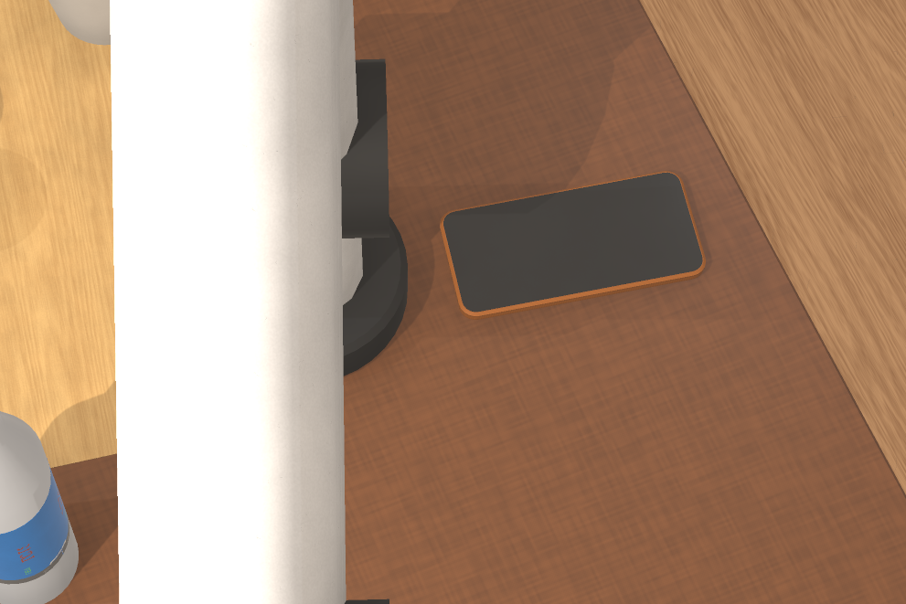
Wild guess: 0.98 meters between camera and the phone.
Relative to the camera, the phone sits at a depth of 1.41 meters.
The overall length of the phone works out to 0.15 meters.
